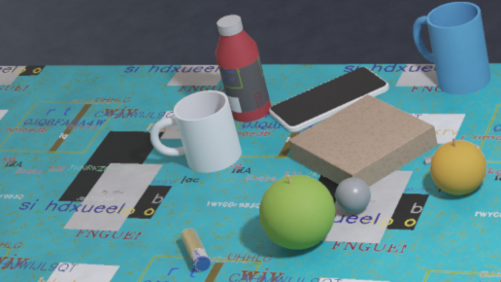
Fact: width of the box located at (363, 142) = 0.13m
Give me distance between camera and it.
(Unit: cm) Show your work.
True size = 13.0 cm (given)
Edge pixels: (315, 170), (410, 115)
Size in pixels = sqrt((410 - 315)**2 + (170 - 115)**2) = 110 px
Focal length ~ 1580 px
Distance = focal length * true size / size in pixels = 1580 * 13.0 / 110 = 186.7 cm
